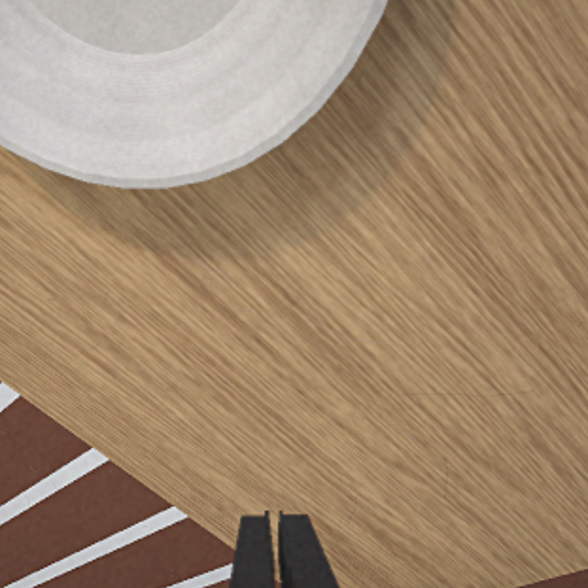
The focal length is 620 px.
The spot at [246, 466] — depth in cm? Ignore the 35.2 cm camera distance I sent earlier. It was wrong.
~29.3 cm
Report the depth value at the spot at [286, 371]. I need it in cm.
~25.6 cm
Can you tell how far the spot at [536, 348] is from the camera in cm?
~23.5 cm
